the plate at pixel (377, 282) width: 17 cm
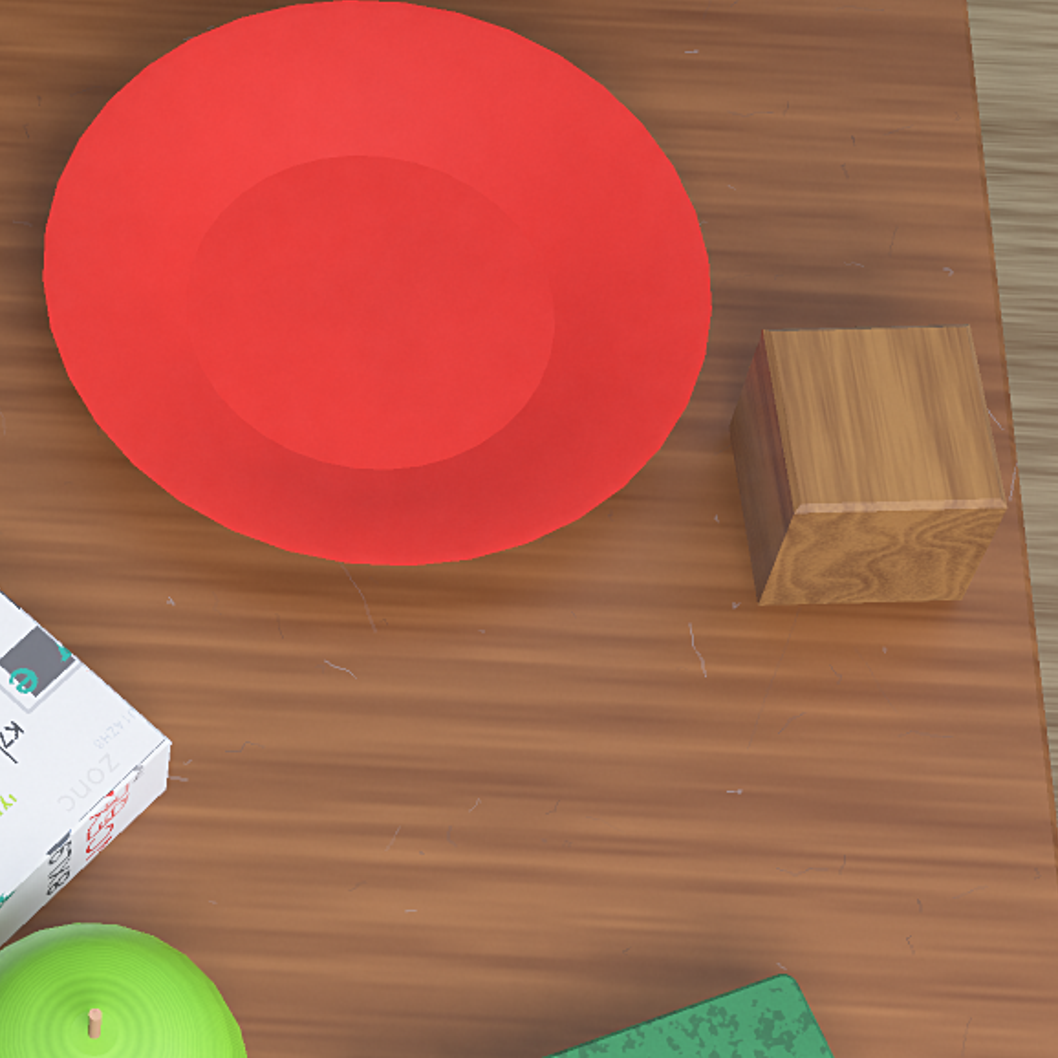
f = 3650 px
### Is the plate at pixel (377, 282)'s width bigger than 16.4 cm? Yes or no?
yes

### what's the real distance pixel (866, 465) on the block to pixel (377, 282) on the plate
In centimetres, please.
14.3

